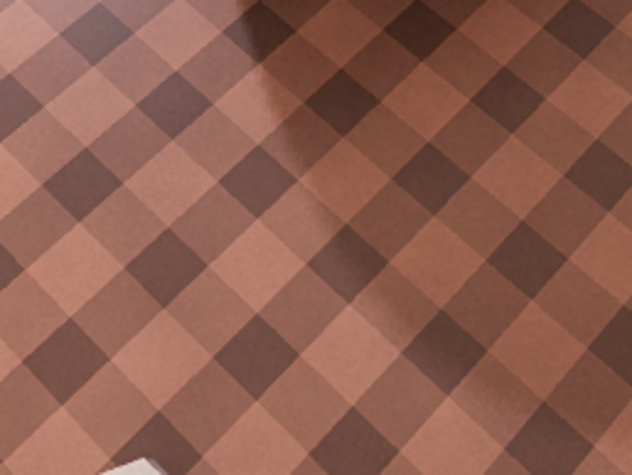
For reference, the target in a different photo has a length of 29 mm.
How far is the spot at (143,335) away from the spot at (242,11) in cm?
9.2 cm
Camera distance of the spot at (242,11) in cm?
20.8 cm
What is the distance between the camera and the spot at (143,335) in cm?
18.1 cm
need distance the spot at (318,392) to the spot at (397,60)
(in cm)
9 cm
